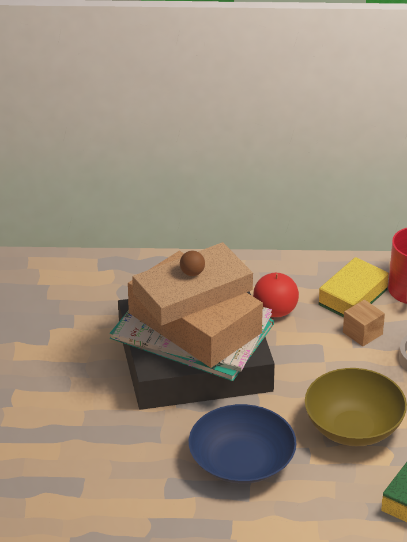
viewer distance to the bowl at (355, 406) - 272 centimeters
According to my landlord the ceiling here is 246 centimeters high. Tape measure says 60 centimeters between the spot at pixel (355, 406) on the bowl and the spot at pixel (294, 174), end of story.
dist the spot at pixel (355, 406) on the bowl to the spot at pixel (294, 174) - 60 centimeters
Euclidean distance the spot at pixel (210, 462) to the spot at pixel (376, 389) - 30 centimeters
